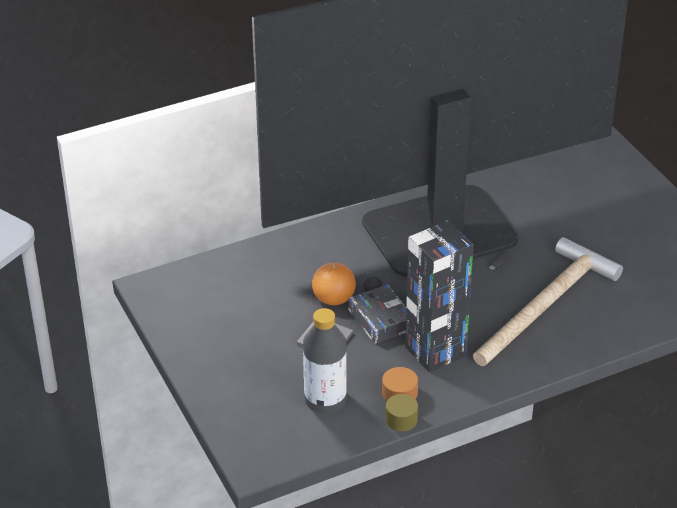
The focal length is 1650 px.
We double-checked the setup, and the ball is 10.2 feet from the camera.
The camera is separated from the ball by 10.2 feet.
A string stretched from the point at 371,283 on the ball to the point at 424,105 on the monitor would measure 1.1 feet.
